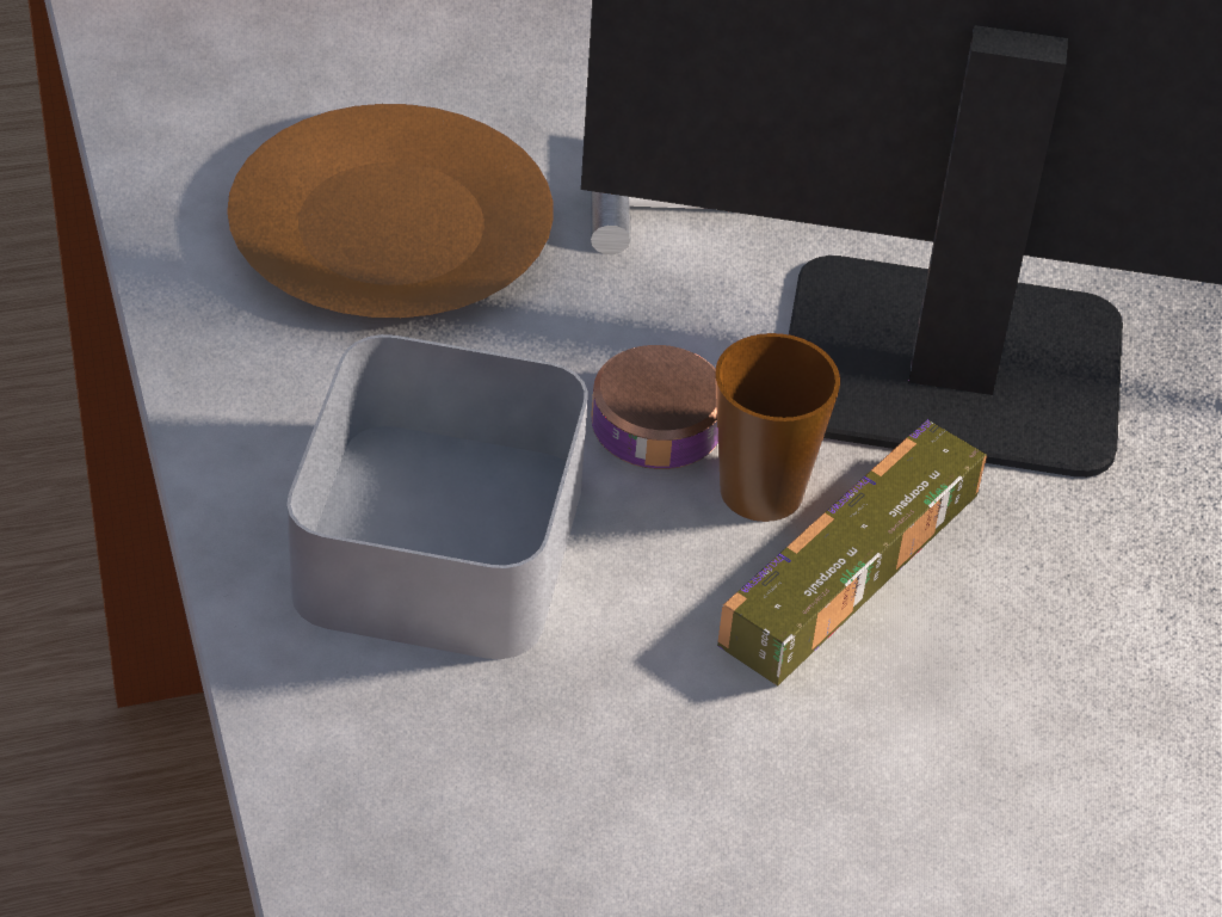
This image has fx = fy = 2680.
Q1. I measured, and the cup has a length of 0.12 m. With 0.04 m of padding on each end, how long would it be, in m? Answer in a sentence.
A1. That comes to 0.2 m.

